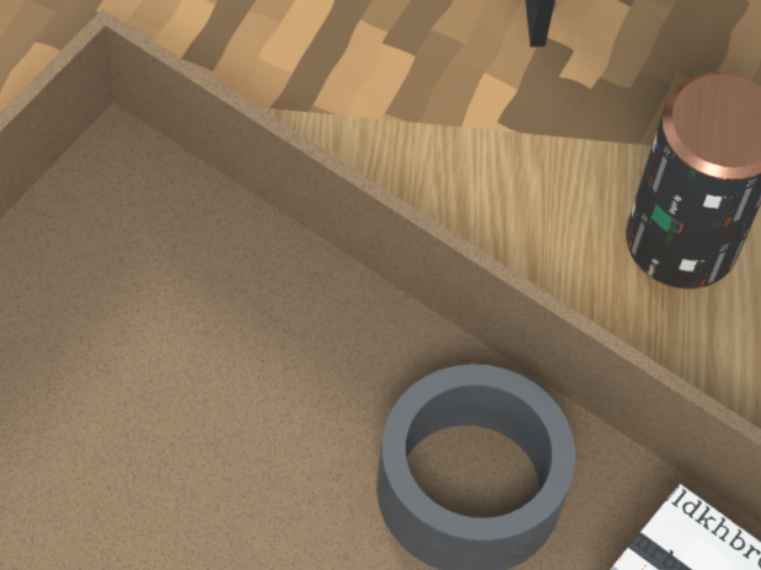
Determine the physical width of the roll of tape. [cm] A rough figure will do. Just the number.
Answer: 10
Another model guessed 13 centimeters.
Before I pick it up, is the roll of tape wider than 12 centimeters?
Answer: No
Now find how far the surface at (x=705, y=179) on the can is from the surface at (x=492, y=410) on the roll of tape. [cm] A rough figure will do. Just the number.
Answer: 16
